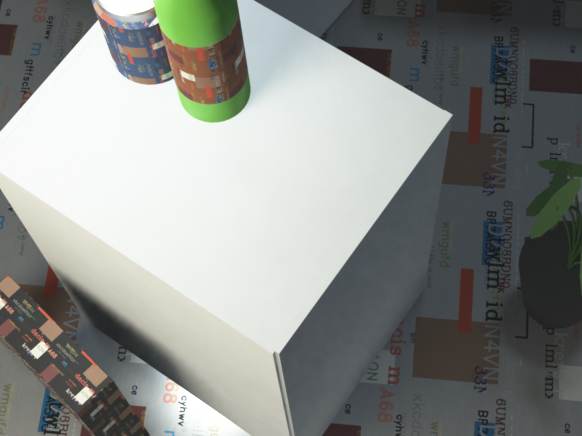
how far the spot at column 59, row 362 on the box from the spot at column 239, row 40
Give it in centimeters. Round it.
48 centimeters

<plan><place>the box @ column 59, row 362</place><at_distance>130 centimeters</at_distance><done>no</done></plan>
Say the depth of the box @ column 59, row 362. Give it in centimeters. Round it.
142 centimeters

